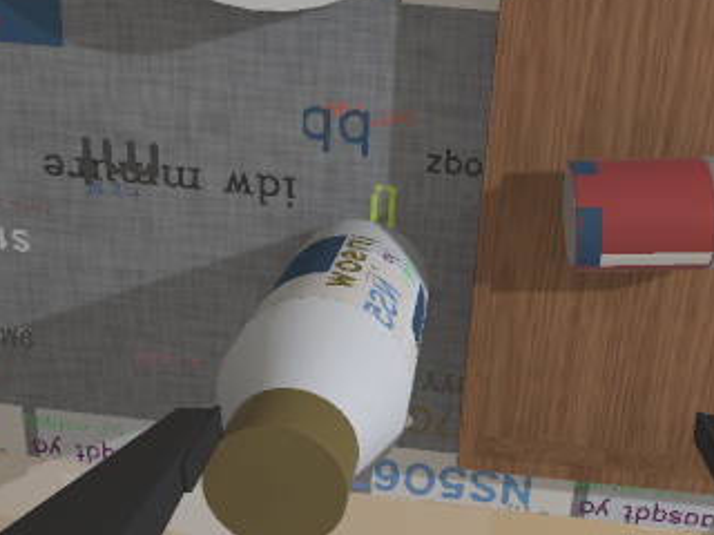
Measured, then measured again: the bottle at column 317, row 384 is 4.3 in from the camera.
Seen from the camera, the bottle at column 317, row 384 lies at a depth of 4.3 in.
